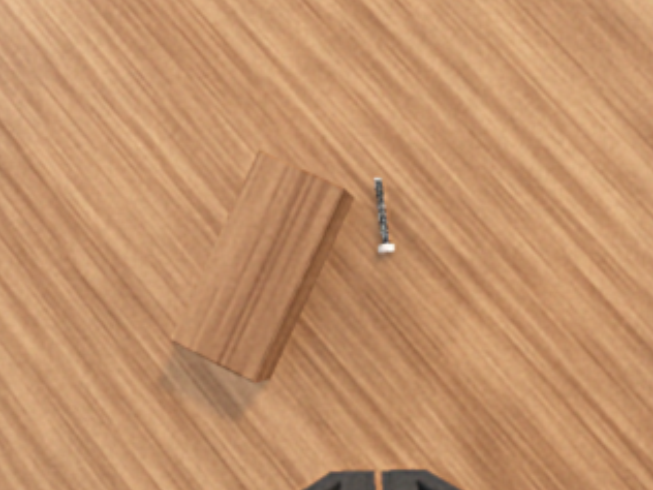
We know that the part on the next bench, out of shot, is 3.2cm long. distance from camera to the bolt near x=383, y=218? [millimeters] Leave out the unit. 289
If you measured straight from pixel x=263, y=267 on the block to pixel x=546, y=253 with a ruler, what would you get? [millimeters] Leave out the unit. 94
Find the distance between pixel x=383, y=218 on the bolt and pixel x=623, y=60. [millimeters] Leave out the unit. 97
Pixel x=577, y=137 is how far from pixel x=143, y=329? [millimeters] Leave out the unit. 165
